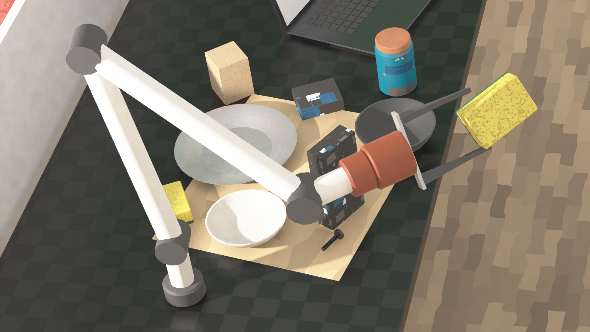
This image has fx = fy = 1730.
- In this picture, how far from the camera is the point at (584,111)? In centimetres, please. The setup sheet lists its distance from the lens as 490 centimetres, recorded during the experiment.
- 490 centimetres
